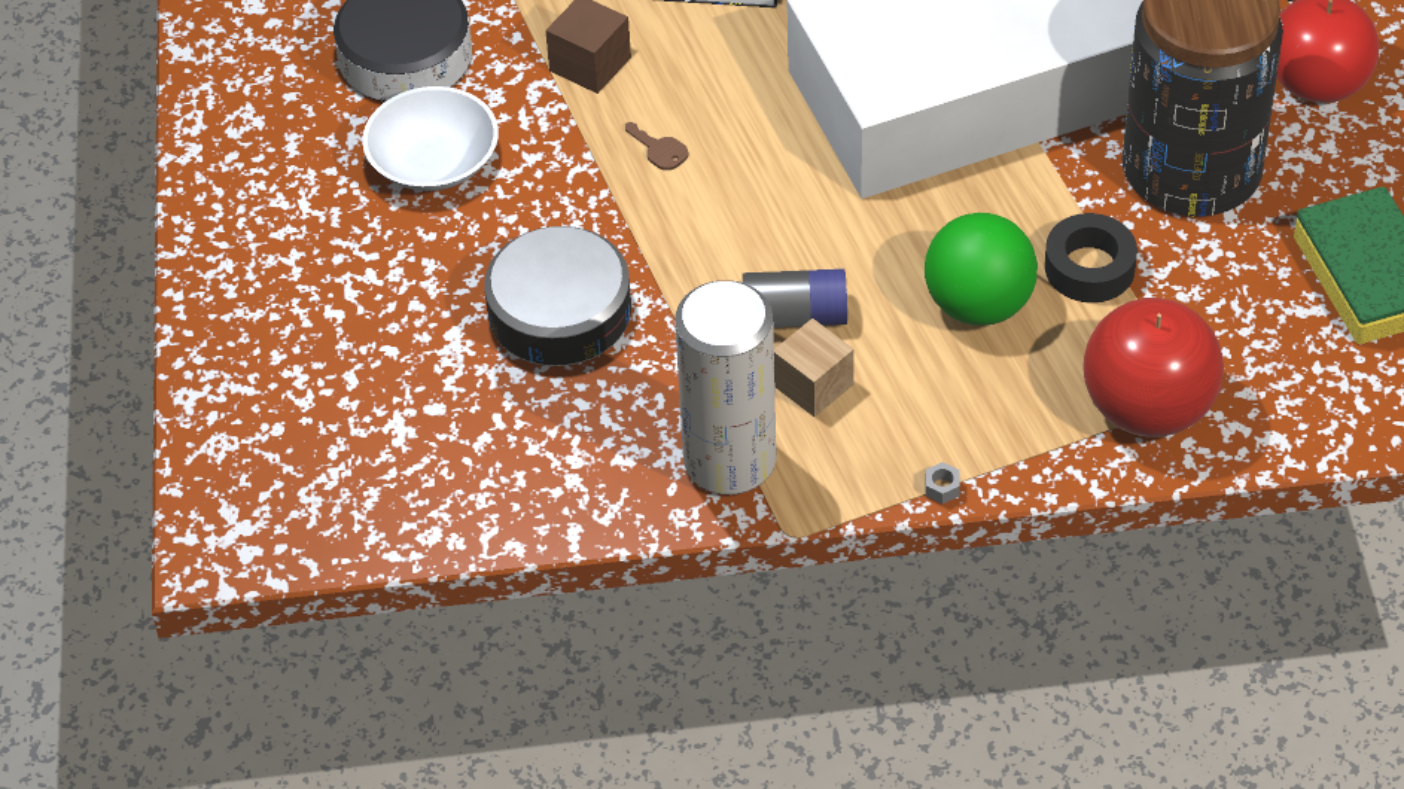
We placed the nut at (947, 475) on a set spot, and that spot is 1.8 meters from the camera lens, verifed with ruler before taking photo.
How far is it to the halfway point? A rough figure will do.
0.9 meters.
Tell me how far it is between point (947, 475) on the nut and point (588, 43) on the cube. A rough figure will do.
0.4 meters.
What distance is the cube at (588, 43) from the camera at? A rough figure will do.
2 meters.
